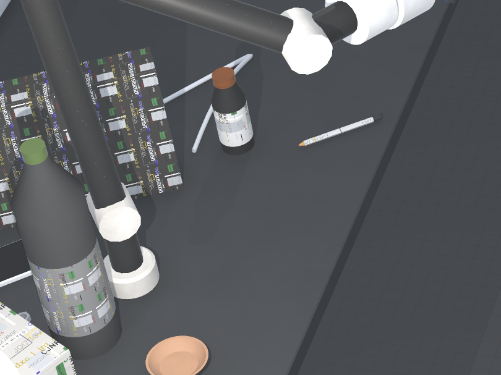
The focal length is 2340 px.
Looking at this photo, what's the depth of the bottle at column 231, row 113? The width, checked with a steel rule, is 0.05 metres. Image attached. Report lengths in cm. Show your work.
Actual size ≈ 5.0 cm (from the question)
Opposite edges: (214, 114), (247, 107)
Apparent size = √((247 - 214)² + (114 - 107)²) = 34 px
Depth = focal length × actual size / apparent size = 2340 × 5.0 / 34 = 344.1 cm
